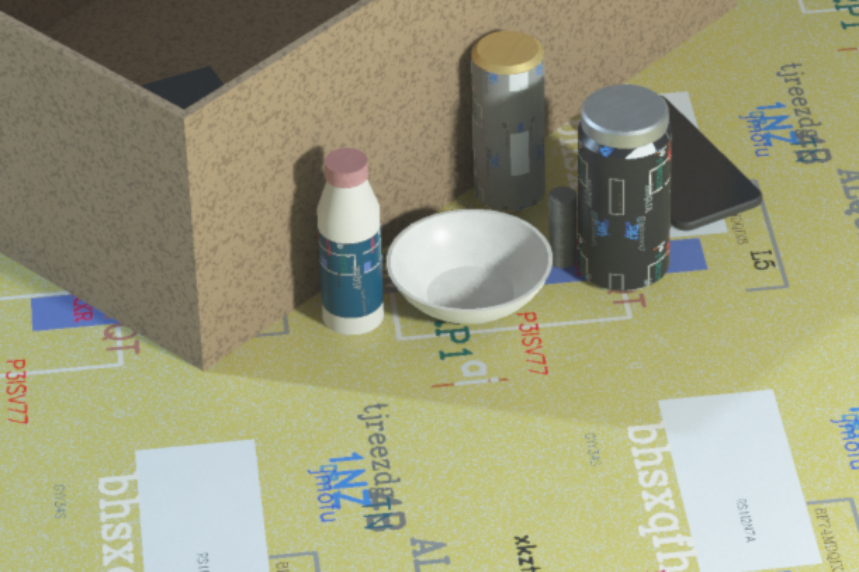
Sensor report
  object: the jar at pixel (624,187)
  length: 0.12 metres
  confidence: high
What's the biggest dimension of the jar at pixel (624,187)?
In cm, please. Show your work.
Physical size ≈ 12.0 cm (given)
Answer: 12.0 cm
